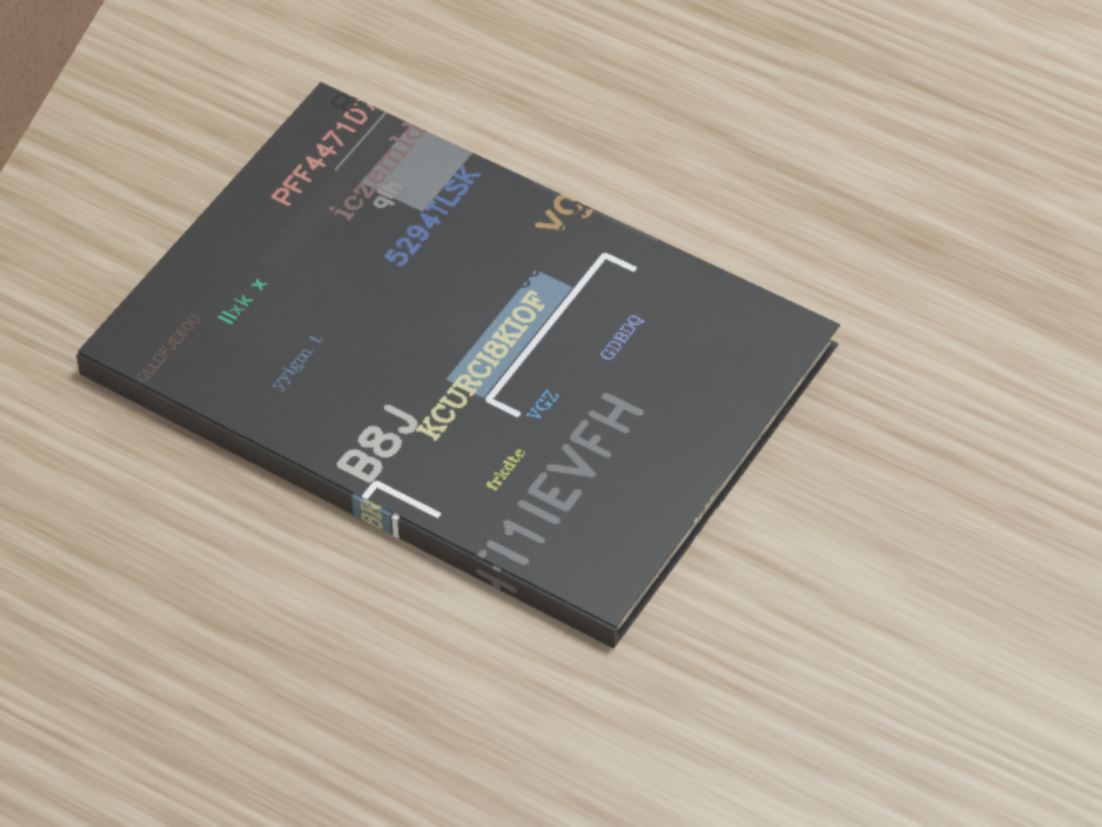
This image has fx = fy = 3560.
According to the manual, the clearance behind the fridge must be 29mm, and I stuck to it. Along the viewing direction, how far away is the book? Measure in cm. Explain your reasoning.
Physical span ≈ 18.5 cm
Endpoints: (199, 215), (731, 488)
Span in the image = √((731 - 199)² + (488 - 215)²) = 598 px
Distance = focal length × physical span / span in the image = 3560 × 18.5 / 598 = 110.1 cm
